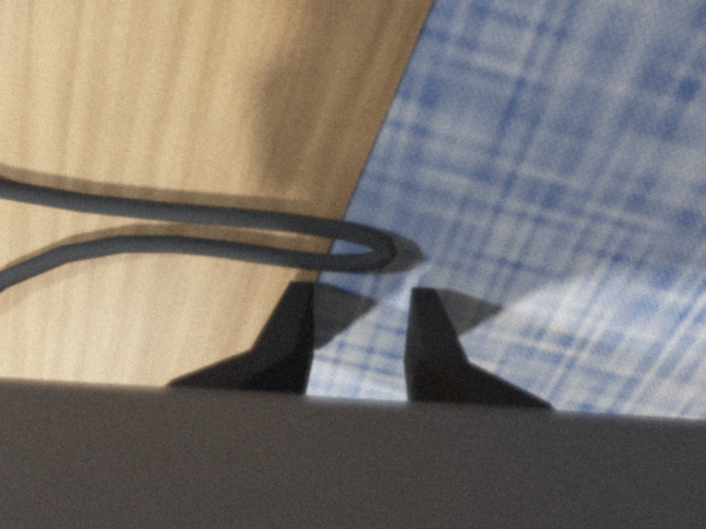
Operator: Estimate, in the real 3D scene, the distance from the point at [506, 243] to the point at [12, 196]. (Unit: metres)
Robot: 0.095 m
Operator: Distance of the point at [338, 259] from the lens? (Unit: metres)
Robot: 0.08 m
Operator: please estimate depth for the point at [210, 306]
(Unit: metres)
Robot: 0.089 m
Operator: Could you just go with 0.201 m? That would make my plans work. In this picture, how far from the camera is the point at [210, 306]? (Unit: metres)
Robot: 0.089 m
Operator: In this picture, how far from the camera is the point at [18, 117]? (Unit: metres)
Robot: 0.074 m
